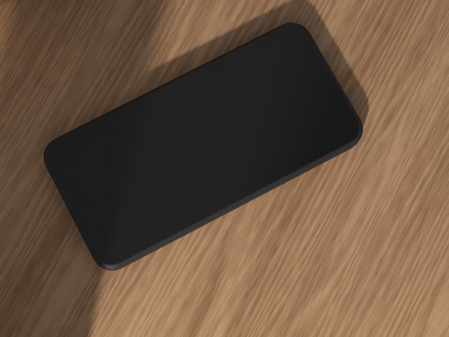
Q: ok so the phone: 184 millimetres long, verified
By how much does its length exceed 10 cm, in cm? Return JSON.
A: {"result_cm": 8.4}
